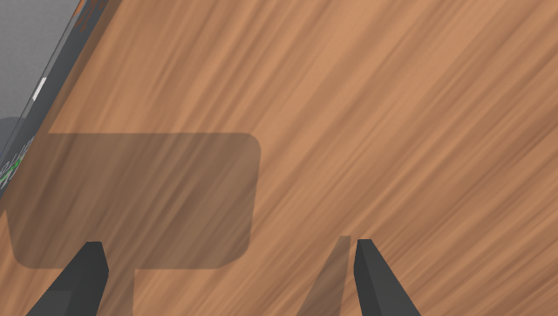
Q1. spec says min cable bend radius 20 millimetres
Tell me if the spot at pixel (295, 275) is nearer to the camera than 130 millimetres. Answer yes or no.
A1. No.

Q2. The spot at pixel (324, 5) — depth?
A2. The camera sees the spot at pixel (324, 5) at a depth of 117 millimetres.

